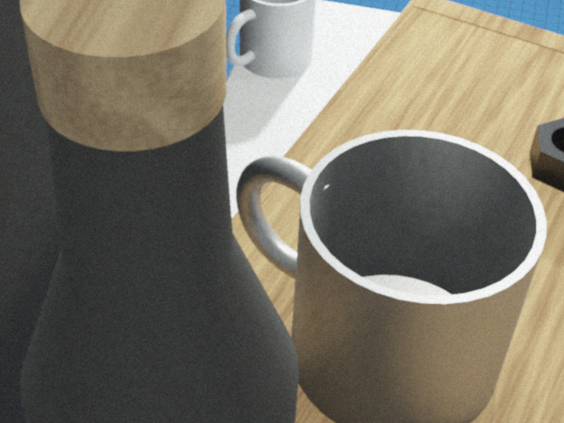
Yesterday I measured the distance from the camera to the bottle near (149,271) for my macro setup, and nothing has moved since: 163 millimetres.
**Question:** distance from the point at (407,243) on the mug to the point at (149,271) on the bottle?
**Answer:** 243 millimetres.

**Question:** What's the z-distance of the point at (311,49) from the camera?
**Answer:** 1014 millimetres.

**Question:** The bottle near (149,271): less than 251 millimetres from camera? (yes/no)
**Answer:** Yes.

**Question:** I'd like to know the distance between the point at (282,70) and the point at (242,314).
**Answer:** 836 millimetres.

